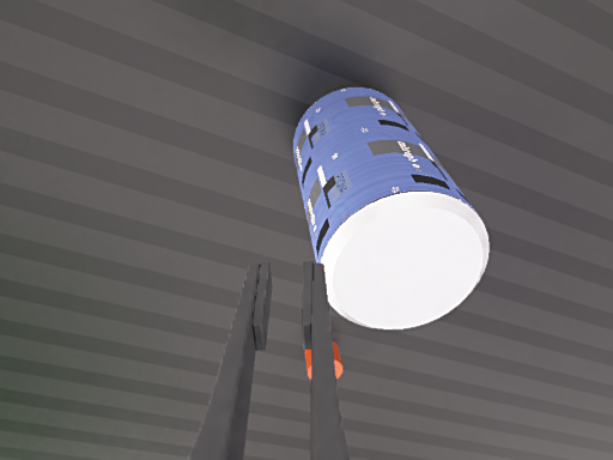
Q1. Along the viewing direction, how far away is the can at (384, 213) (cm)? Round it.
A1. Close to 18 centimeters.

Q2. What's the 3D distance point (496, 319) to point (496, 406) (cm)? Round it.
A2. About 11 centimeters, straight-line.

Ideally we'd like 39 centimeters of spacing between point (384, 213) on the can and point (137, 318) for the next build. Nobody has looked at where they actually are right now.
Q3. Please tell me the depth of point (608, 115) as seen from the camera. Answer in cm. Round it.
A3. Roughly 31 centimeters.

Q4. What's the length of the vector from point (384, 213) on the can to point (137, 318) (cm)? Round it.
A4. Looks like 23 centimeters.

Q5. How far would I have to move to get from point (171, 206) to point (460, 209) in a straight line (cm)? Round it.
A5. Close to 18 centimeters.

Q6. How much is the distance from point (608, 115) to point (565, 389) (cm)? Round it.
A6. Somewhere around 26 centimeters.

